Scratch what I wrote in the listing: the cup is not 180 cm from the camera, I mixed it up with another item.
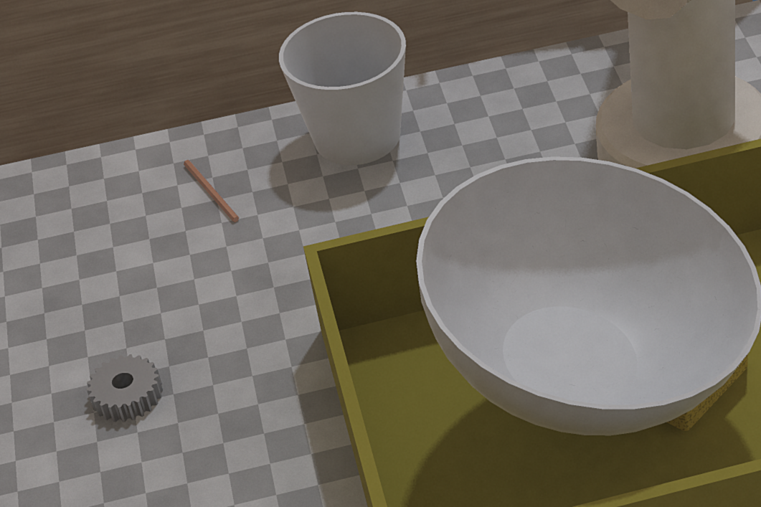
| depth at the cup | 136.3 cm |
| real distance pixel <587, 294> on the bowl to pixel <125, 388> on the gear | 29.8 cm |
